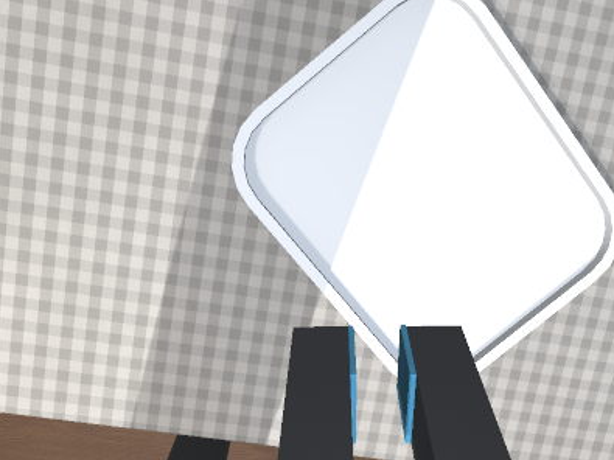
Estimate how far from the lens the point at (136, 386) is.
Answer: 40 centimetres
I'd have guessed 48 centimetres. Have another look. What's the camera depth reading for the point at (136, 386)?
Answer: 40 centimetres
